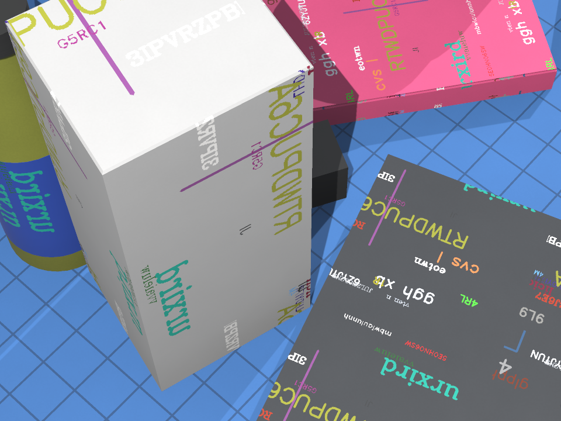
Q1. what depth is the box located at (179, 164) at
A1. 41 centimetres

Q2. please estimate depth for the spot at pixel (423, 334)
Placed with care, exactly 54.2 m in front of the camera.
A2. I think there's been a mix-up: it looks like 54.2 centimetres, not 54.2 m.

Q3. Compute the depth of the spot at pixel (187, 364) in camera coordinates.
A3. 54.7 centimetres

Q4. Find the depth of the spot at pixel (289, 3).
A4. 64.1 centimetres

